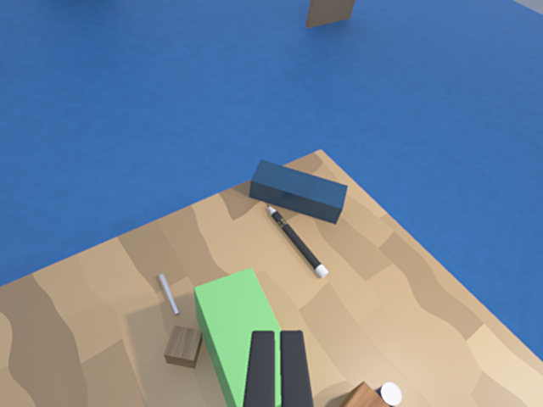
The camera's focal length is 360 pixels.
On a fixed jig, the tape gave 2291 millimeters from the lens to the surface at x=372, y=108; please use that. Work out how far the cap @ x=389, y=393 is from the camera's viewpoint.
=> Roughly 417 millimeters
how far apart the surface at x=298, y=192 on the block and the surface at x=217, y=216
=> Roughly 132 millimeters
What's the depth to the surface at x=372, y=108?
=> 2291 millimeters
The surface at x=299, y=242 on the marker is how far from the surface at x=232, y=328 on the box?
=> Roughly 198 millimeters
